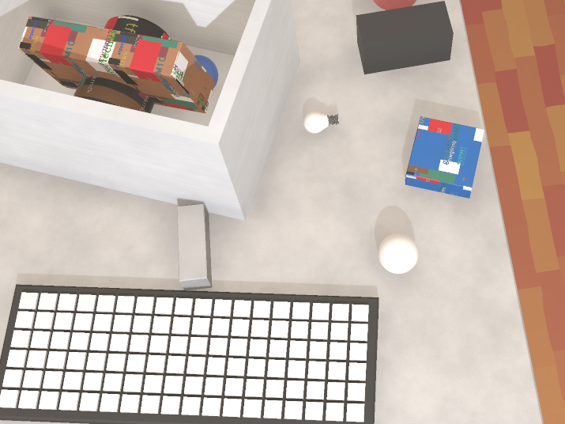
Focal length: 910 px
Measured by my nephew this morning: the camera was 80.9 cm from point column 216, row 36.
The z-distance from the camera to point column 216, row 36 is 80.9 cm.
